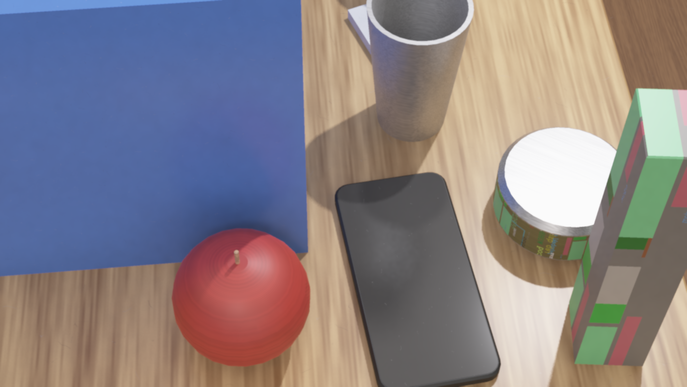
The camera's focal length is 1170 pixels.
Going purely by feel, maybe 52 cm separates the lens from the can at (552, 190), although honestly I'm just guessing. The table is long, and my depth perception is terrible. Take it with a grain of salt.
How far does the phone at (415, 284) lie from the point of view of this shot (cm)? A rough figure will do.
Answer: about 71 cm
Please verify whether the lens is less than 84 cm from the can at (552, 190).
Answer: yep
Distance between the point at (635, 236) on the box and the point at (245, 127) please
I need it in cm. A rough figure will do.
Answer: about 21 cm
